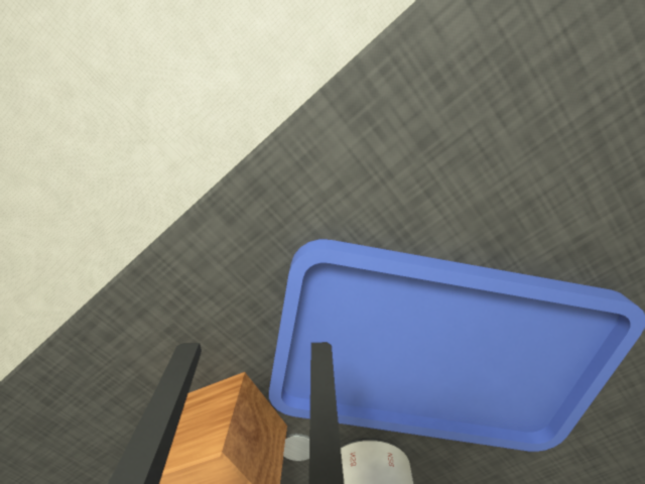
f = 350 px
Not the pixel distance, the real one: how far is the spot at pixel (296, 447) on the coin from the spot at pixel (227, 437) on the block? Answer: 79 mm
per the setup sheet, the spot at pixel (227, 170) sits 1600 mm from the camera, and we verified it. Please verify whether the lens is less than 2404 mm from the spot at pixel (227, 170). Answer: Yes
